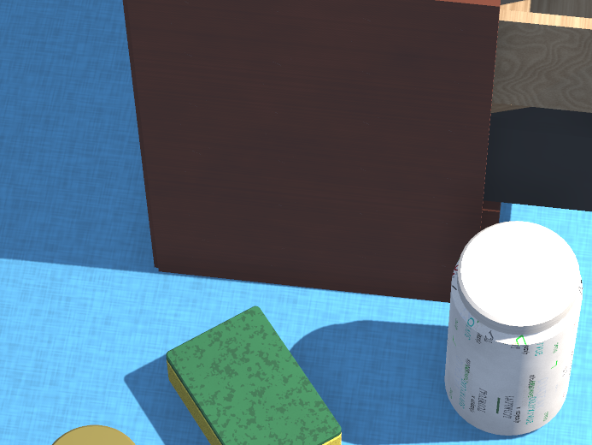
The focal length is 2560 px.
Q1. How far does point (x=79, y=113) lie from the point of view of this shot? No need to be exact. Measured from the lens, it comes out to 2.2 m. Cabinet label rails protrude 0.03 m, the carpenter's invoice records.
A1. 2.2 m.

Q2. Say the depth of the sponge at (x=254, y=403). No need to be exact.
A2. 2 m.

